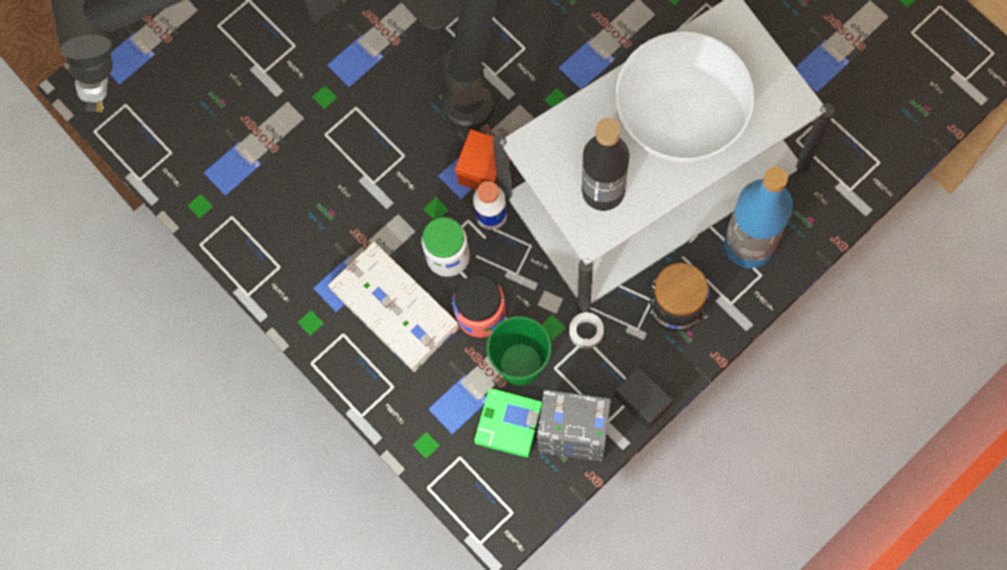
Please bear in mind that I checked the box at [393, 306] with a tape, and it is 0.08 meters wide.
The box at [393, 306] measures 0.08 meters across.
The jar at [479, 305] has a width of 0.06 meters.
